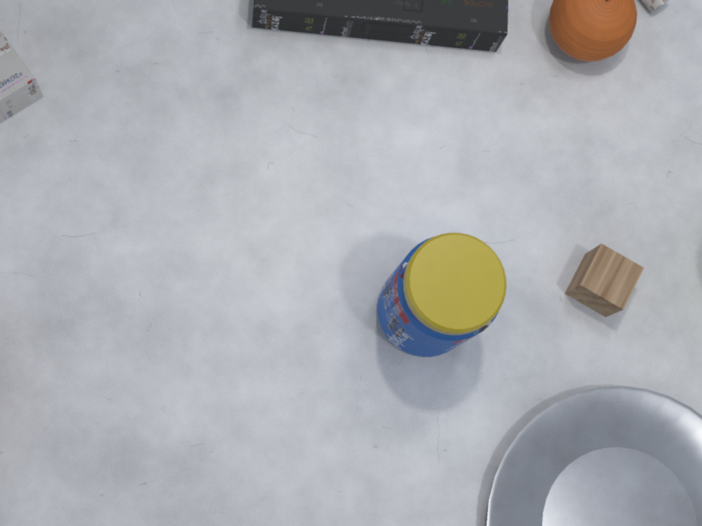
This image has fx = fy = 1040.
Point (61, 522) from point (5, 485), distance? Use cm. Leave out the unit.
4.7
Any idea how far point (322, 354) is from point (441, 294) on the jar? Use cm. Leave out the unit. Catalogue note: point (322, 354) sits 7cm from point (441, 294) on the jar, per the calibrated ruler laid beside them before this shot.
7
